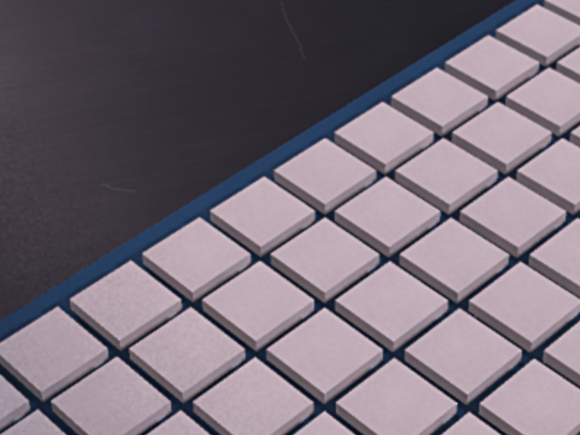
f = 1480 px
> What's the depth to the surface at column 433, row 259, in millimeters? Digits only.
306
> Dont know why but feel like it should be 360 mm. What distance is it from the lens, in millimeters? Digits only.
306
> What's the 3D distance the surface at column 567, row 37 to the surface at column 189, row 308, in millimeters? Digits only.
128
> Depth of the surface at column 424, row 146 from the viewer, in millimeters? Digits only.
337
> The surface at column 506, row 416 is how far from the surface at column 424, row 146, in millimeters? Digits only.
82
